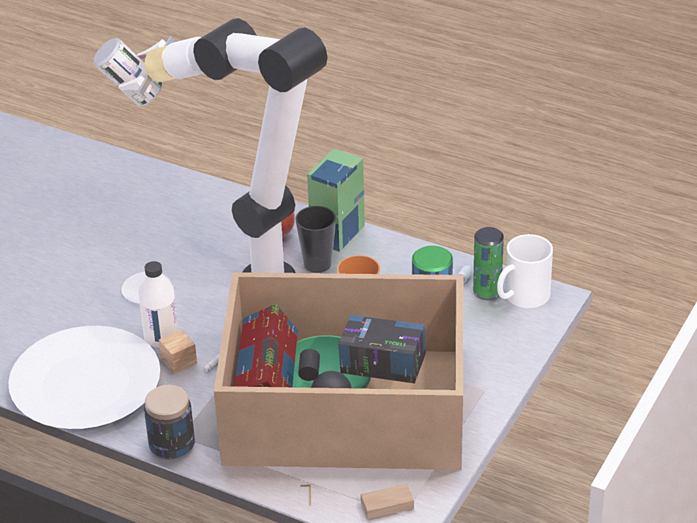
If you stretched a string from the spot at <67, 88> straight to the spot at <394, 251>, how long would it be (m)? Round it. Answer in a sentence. The spot at <67, 88> and the spot at <394, 251> are 2.1 m apart.
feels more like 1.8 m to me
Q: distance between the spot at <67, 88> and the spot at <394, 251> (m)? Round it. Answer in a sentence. The distance from the spot at <67, 88> to the spot at <394, 251> is 2.1 m.
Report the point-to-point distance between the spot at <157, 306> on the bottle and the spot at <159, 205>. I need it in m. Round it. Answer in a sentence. The segment joining the spot at <157, 306> on the bottle and the spot at <159, 205> has a length of 0.5 m.
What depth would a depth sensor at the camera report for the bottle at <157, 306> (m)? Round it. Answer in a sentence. Relative to the camera, the bottle at <157, 306> sits at a depth of 3.2 m.
